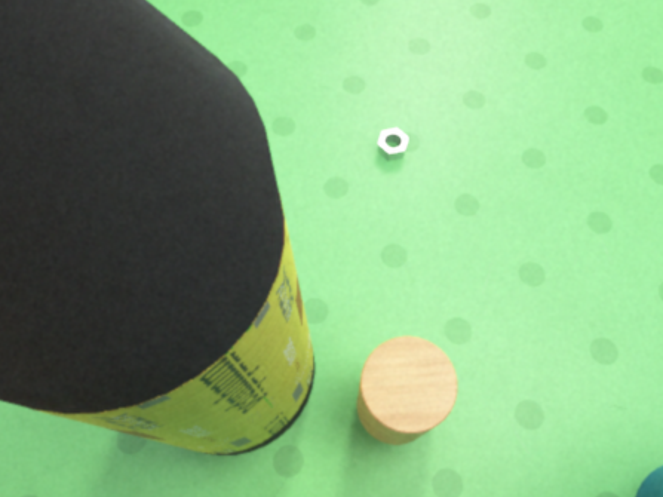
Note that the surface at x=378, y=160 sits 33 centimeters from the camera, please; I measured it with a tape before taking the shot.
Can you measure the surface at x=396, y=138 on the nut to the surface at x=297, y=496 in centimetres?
21 centimeters
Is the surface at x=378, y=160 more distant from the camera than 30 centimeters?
Yes
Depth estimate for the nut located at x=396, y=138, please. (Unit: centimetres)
33 centimeters
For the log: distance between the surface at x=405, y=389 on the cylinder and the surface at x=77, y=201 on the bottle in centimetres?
16 centimeters
